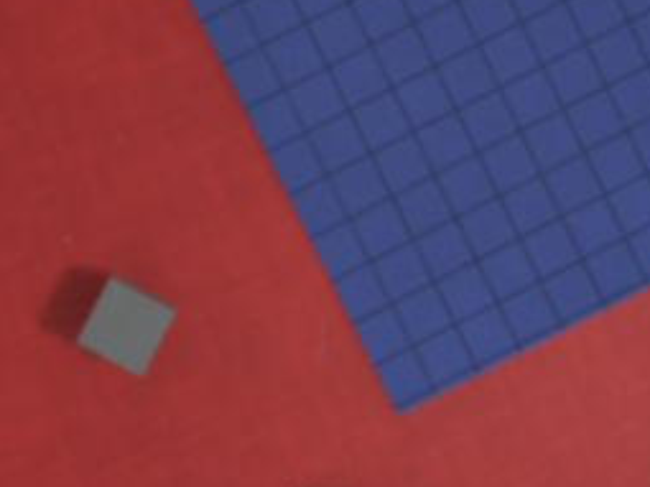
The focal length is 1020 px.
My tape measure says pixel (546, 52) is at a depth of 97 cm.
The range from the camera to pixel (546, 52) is 97 cm.
